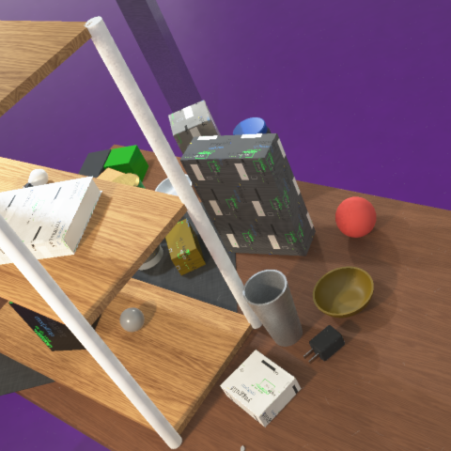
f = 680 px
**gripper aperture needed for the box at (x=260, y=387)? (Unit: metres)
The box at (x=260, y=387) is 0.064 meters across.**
0.064

